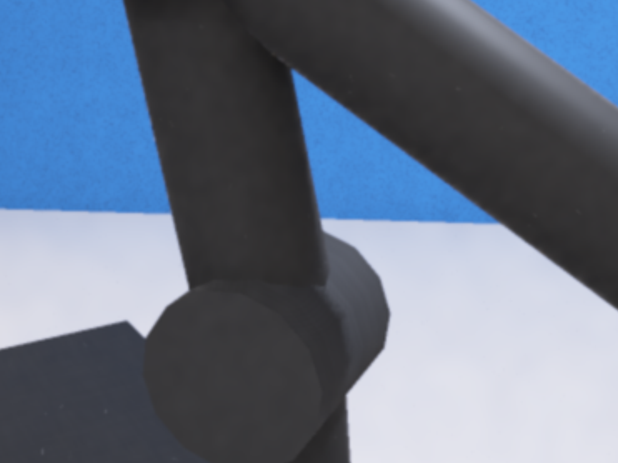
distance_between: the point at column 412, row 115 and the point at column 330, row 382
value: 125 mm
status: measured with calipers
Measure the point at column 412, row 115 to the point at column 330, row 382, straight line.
125 mm
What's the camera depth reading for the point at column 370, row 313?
539 mm
